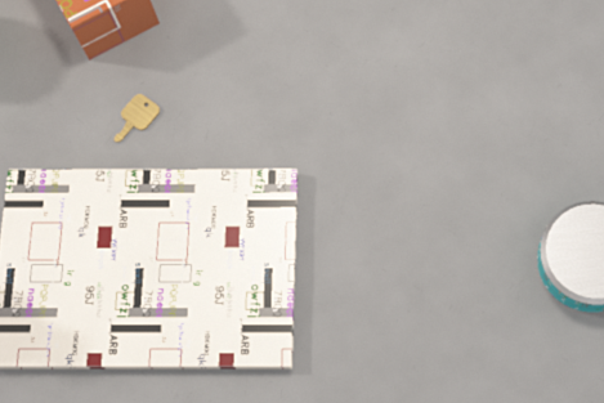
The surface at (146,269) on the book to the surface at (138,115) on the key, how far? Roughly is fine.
Roughly 14 cm.
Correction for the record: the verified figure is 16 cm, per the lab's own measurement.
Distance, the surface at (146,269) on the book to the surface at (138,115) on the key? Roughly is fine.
It's 16 cm, as stated.
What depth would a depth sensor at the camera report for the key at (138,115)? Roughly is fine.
That's 127 cm.
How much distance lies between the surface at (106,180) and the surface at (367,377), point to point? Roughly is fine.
It comes to 31 cm.
